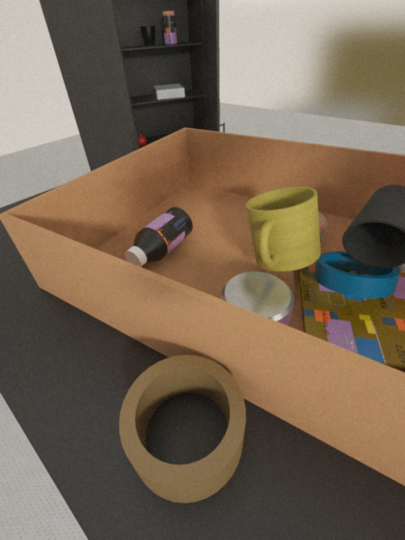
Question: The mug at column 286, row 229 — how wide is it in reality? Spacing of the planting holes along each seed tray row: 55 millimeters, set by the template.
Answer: 80 millimeters

